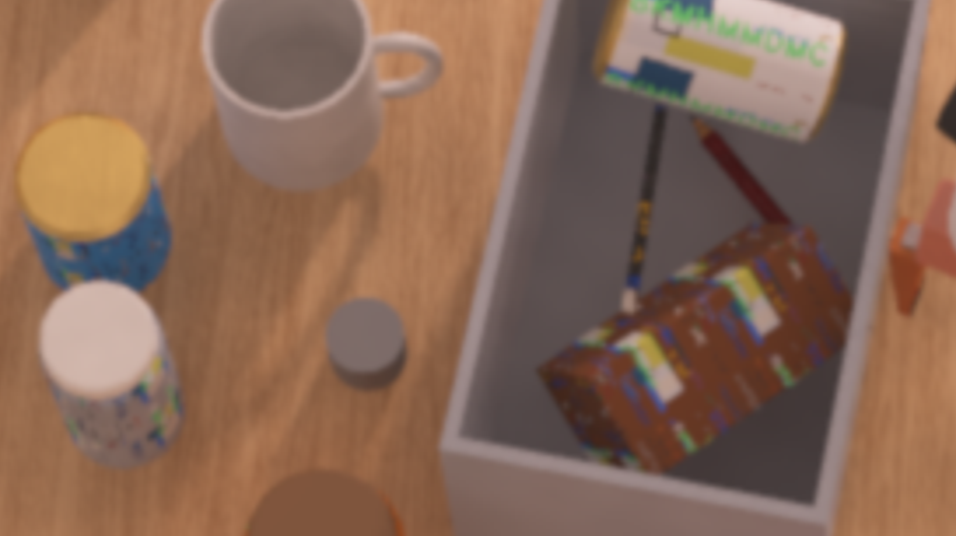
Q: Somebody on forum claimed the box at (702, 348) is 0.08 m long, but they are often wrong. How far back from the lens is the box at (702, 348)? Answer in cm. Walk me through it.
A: Actual size ≈ 16.3 cm
Edges: (575, 437), (830, 264)
Size in pixels = √((830 − 575)² + (437 − 264)²) = 308 px
Focal length ≈ 4440 px
Depth = focal length × actual size / size in pixels = 4440 × 16.3 / 308 = 235.0 cm
